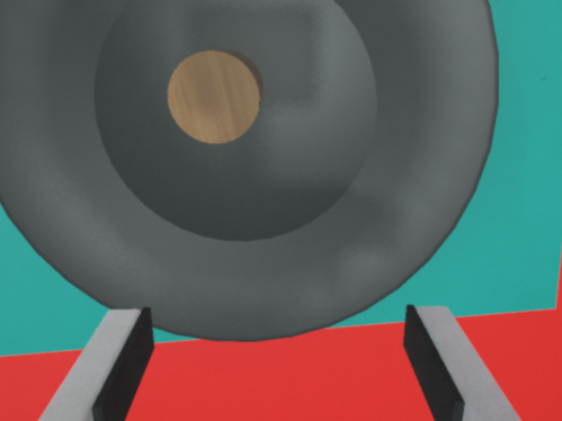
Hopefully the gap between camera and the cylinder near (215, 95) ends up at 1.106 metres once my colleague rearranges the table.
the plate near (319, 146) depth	0.236 metres
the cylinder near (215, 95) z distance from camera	0.187 metres
